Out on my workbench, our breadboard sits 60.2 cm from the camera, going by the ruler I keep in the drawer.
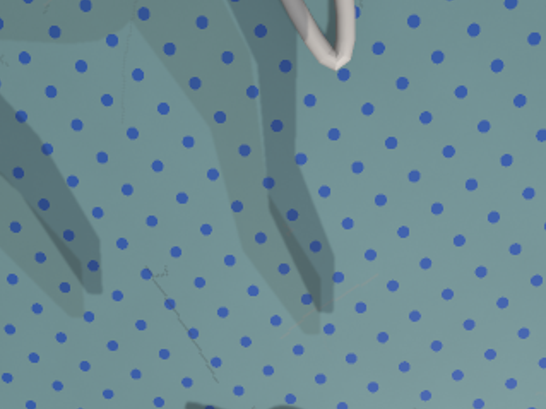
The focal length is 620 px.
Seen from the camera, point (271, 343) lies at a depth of 19.1 cm.
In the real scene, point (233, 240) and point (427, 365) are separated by 7.1 cm, point to point.
